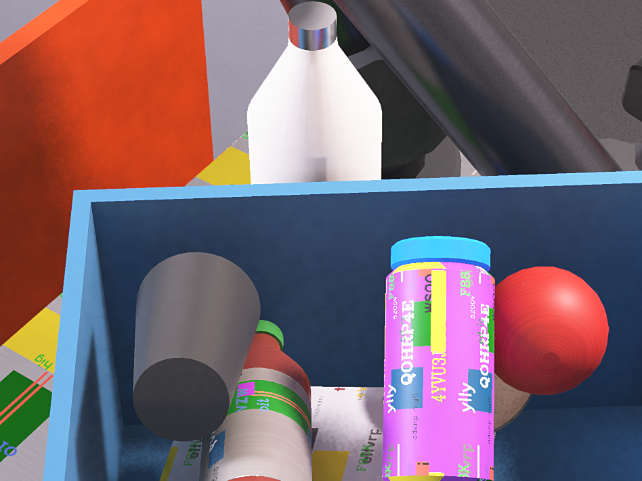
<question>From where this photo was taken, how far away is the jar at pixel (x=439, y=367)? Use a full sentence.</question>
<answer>The distance between the lens and the jar at pixel (x=439, y=367) is 37.2 inches.</answer>
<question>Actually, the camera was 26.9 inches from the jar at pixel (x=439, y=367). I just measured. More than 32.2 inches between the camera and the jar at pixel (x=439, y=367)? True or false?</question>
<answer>False.</answer>
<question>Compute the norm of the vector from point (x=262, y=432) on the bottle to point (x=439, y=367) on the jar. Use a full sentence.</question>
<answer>The vector from point (x=262, y=432) on the bottle to point (x=439, y=367) on the jar has a length of 3.2 inches.</answer>
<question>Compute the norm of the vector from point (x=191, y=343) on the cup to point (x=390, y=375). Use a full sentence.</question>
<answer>The Euclidean distance from point (x=191, y=343) on the cup to point (x=390, y=375) measures 3.3 inches.</answer>
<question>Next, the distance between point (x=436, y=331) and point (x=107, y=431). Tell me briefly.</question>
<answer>Straight-line distance, point (x=436, y=331) to point (x=107, y=431): 7.6 inches.</answer>
